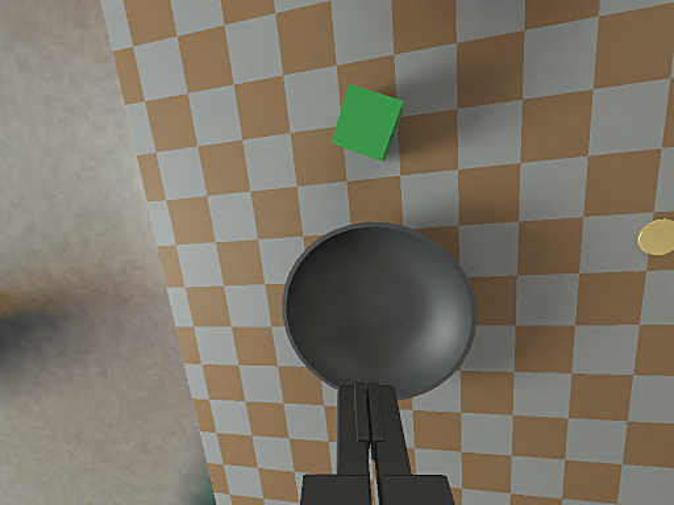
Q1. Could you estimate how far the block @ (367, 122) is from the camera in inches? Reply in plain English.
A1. It's roughly 6 in from the lens.

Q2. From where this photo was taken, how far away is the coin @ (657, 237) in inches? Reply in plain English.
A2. 7 in or so.

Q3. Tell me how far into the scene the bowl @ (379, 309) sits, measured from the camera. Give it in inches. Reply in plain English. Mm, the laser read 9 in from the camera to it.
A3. The answer is 9 in.

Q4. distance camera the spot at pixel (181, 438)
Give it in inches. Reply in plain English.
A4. 56 in.

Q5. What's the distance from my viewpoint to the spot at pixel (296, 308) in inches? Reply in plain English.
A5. 9 in from the camera.

